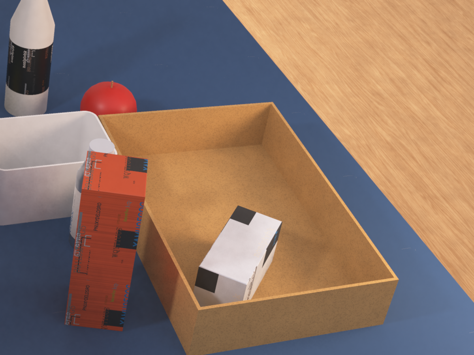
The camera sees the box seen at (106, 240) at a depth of 1.25 meters.
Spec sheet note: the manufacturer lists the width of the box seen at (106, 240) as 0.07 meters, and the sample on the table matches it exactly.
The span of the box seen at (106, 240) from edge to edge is 0.07 meters.
